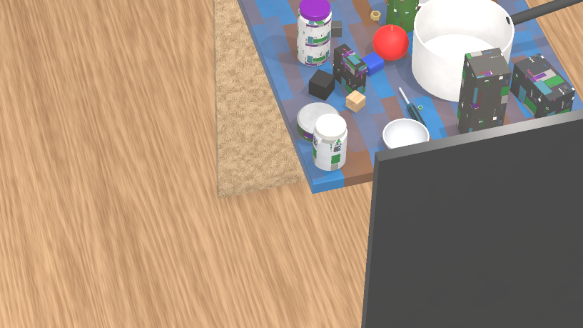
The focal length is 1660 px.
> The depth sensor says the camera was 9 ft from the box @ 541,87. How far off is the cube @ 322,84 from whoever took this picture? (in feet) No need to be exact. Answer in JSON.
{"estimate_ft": 9}
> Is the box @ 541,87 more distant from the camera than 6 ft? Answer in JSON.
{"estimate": true}
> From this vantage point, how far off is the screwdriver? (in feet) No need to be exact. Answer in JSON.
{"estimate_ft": 9}
